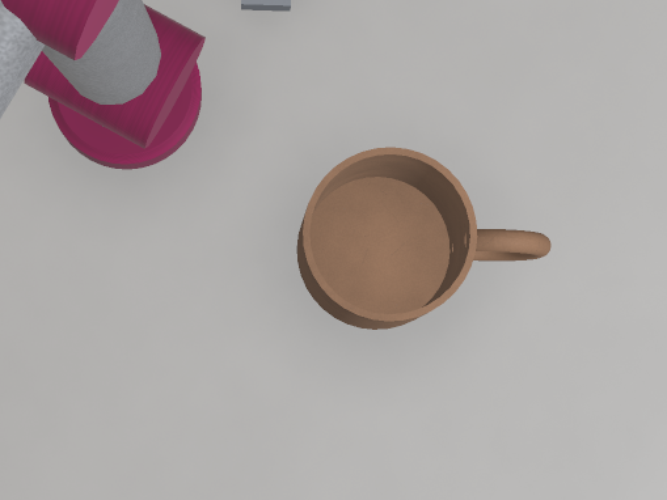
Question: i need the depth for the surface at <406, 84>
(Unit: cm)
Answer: 128.4 centimeters

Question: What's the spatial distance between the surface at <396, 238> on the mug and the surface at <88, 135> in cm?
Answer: 15 centimeters

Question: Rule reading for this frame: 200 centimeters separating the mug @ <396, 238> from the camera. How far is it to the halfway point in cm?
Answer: 100 centimeters

